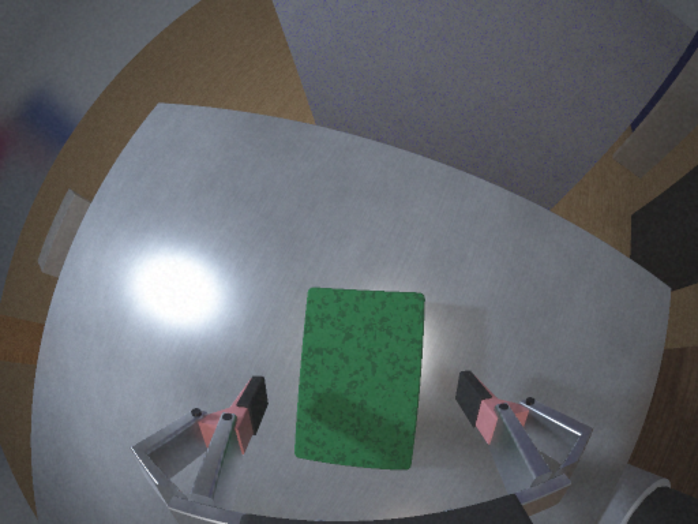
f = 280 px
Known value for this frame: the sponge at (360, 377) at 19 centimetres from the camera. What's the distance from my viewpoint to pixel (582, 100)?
~39 centimetres

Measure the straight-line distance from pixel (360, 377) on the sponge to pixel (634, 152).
~249 centimetres

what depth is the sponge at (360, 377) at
19 centimetres

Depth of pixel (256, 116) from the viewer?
~33 centimetres

